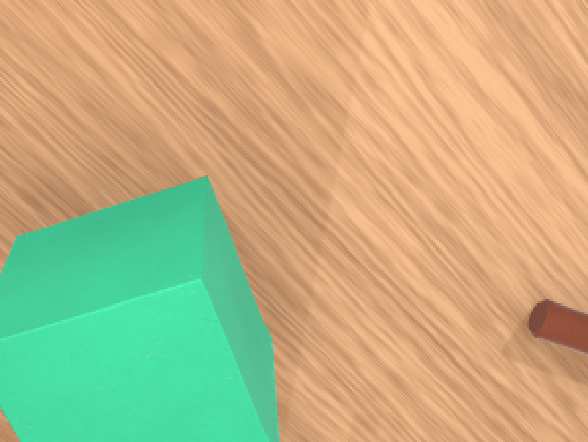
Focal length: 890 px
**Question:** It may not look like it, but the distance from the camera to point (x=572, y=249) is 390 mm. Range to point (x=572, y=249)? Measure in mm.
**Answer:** 390

